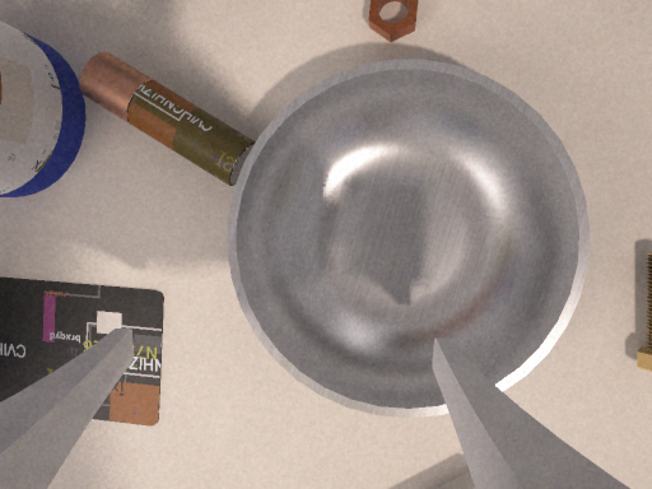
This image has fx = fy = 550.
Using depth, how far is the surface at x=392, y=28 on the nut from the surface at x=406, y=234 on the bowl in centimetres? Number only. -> 7.1
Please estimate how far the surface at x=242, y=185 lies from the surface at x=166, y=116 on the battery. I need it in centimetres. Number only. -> 4
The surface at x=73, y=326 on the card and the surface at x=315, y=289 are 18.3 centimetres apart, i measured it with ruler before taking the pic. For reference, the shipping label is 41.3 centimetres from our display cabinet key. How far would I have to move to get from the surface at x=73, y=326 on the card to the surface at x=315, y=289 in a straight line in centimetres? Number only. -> 18.3
